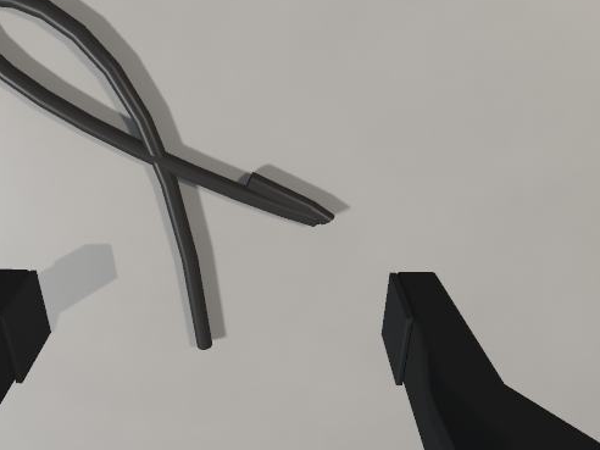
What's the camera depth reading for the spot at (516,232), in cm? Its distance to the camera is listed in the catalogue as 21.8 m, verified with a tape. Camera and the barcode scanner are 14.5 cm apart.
That 21.8 m doesn't fit this picture. I'd estimate 21.8 cm.
